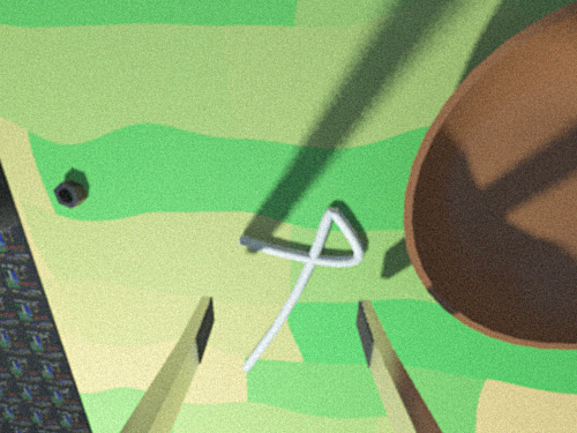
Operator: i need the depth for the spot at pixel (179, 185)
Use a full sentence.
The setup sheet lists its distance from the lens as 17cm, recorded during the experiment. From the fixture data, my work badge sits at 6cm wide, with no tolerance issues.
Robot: The spot at pixel (179, 185) sits 17cm from the camera.
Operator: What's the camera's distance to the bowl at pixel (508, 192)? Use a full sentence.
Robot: The bowl at pixel (508, 192) has a depth from the camera of 15cm.
